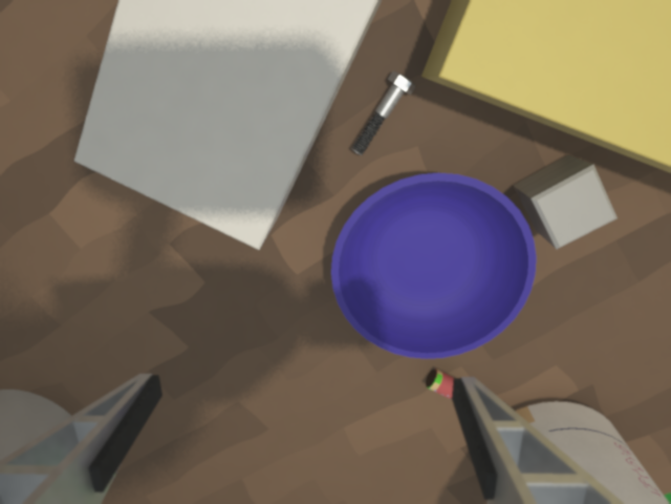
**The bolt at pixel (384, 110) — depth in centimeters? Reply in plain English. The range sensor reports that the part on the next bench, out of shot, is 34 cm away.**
In camera coordinates, the bolt at pixel (384, 110) has a depth of 17.5 cm.

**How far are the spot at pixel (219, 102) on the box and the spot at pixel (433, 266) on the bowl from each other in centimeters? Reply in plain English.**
As the crow flies, the spot at pixel (219, 102) on the box to the spot at pixel (433, 266) on the bowl is 11.4 cm.

